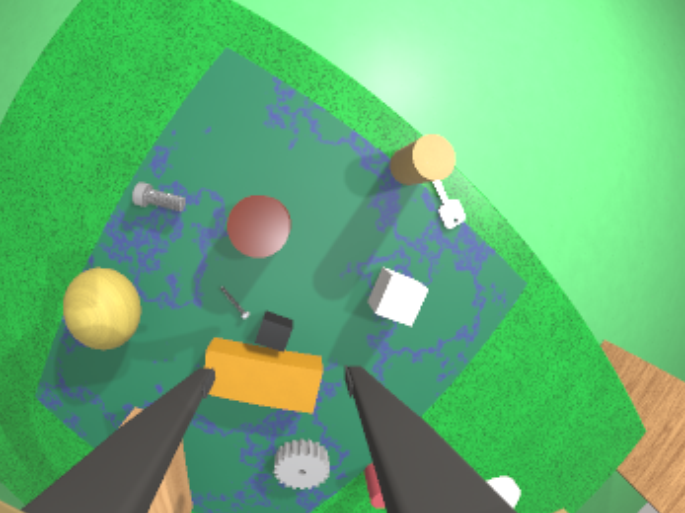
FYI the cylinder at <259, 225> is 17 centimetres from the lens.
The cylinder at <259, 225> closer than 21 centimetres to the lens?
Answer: Yep.
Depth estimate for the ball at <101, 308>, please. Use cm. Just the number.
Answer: 15
